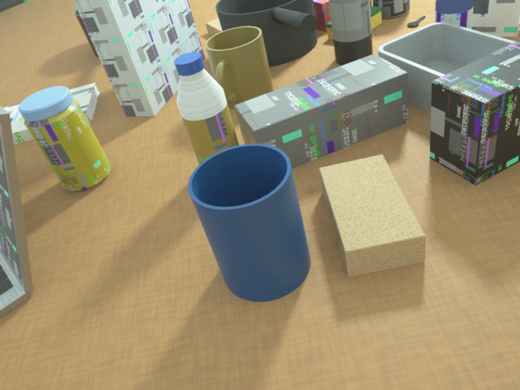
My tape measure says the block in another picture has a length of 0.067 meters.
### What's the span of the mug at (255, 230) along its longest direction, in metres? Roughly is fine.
0.14 meters

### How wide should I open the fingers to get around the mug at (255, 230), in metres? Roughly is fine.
0.08 meters

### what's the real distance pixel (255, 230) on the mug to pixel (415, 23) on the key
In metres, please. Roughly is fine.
0.61 meters

